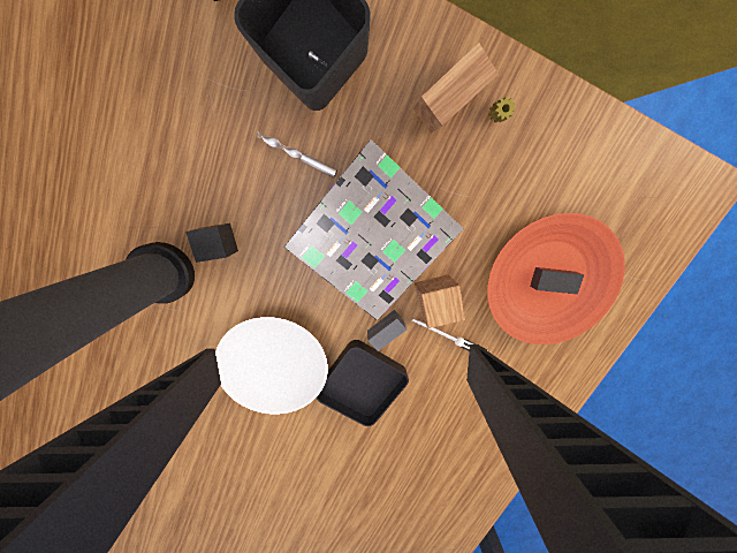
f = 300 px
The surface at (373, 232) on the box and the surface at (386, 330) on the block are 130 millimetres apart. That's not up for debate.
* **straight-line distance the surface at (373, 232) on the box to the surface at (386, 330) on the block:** 130 millimetres.
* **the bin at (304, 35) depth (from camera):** 306 millimetres.
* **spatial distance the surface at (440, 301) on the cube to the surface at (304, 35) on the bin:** 320 millimetres.
